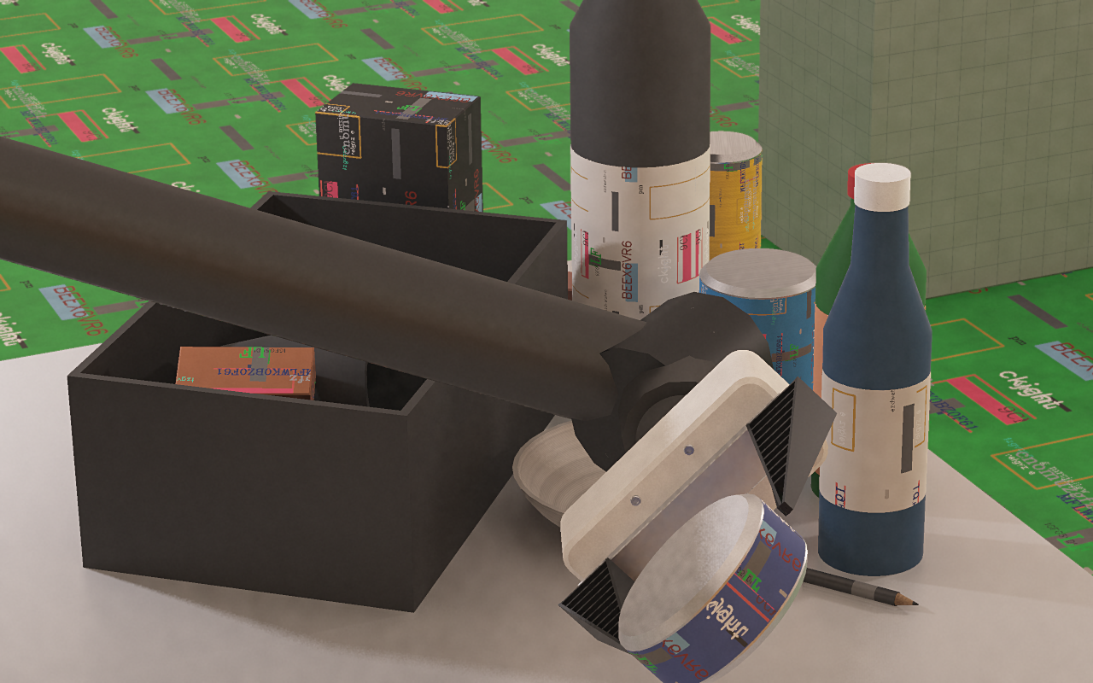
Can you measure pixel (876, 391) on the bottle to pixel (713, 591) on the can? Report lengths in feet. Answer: about 1.5 feet
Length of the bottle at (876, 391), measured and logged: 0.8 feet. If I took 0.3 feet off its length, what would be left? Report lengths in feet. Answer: 0.5 feet
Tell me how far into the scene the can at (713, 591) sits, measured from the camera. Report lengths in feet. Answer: about 4.2 feet
